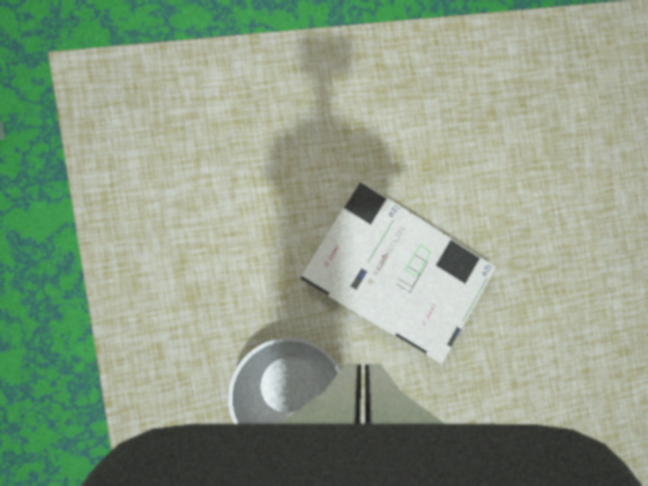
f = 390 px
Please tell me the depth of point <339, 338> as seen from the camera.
41.1 centimeters
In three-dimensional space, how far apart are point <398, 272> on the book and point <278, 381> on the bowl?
16.7 centimeters
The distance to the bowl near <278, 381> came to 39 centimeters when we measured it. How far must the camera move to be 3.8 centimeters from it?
35.2 centimeters
